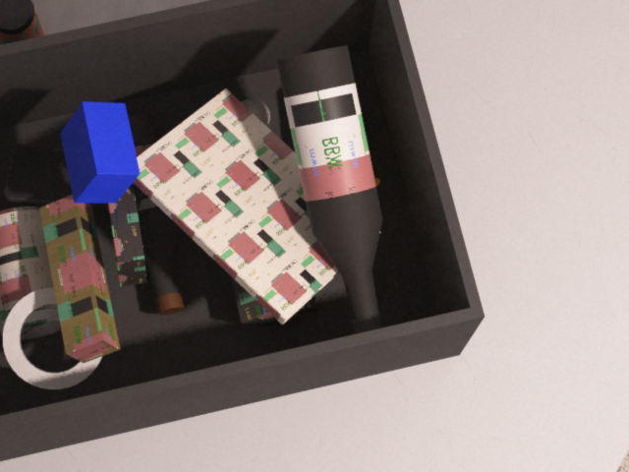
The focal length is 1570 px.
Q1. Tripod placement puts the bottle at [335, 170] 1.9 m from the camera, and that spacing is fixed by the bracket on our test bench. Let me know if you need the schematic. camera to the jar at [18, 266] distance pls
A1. roughly 2.04 m

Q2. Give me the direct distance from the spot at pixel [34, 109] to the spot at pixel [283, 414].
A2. roughly 0.54 m

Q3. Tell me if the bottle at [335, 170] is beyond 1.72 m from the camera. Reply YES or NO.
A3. YES

